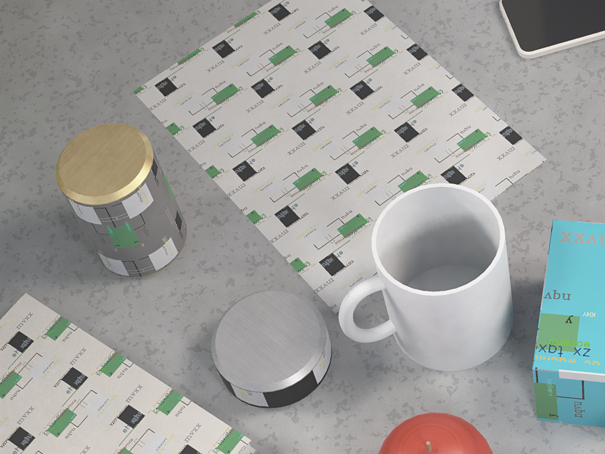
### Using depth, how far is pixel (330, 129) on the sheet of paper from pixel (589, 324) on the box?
Approximately 0.32m

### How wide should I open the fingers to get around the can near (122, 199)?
Approximately 0.072m

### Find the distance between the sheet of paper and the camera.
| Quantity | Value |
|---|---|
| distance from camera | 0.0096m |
Roughly 1.168m. The 0.0096m figure must have the wrong number or unit.

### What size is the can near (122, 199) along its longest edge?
Approximately 0.125m

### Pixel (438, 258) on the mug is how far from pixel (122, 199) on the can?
Approximately 0.238m

